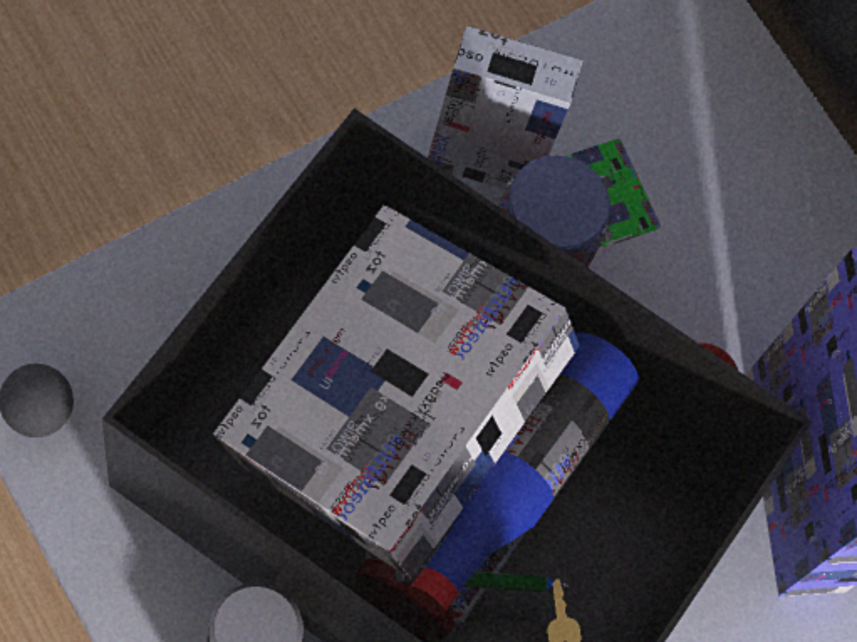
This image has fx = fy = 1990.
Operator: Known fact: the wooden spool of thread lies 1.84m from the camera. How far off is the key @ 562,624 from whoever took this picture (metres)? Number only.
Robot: 1.46
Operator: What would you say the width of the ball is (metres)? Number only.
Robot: 0.05
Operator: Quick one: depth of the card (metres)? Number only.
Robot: 1.64
